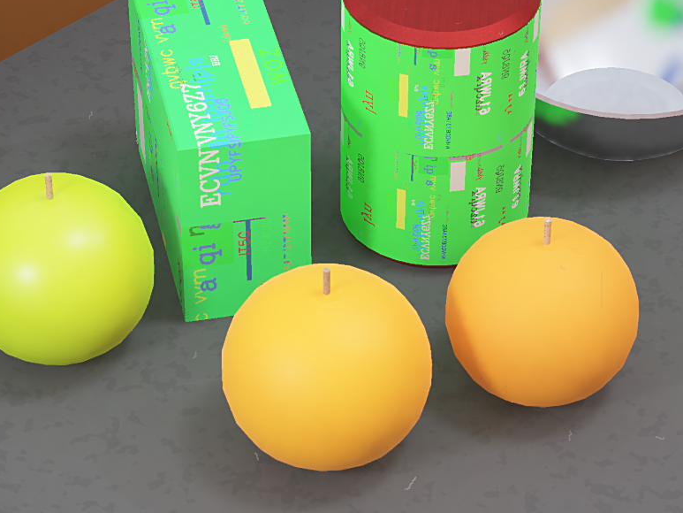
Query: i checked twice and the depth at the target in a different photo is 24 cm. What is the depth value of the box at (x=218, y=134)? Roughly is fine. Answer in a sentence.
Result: Measured from the camera, the box at (x=218, y=134) is 92 cm away.
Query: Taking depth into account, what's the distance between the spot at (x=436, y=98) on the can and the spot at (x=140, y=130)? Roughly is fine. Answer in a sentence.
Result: The spot at (x=436, y=98) on the can and the spot at (x=140, y=130) are 15 cm apart.
